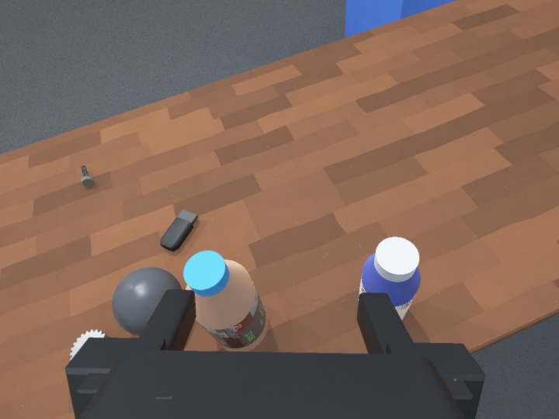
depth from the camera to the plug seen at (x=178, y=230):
41.2 cm
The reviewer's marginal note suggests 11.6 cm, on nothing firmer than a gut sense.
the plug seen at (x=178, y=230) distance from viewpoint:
41.2 cm
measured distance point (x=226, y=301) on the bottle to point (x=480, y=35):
58.7 cm
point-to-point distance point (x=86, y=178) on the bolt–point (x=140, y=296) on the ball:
24.3 cm
